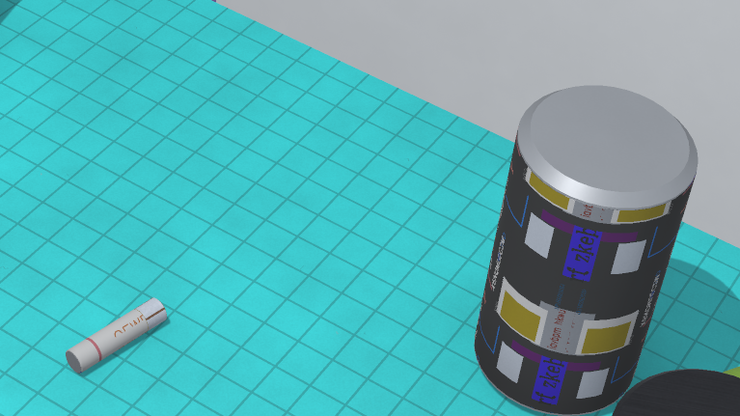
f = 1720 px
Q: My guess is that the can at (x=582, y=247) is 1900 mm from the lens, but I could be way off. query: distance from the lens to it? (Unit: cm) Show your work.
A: True size: about 6.4 cm
Opposite edges: (496, 231), (666, 269)
Size in pixels = sqrt((666 - 496)^2 + (269 - 231)^2) = 174 px
Depth = focal length * true size / size in pixels = 1720 * 6.4 / 174 = 63.3 cm
